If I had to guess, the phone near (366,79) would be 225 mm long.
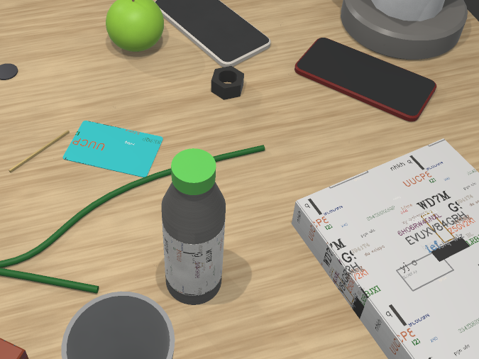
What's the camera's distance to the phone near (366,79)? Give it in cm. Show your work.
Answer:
Real size: about 14.2 cm
Edges: (306, 51), (426, 103)
Size in pixels = sqrt((426 - 306)^2 + (103 - 51)^2) = 131 px
Focal length: about 650 px
Depth = focal length * real size / size in pixels = 650 * 14.2 / 131 = 70.5 cm
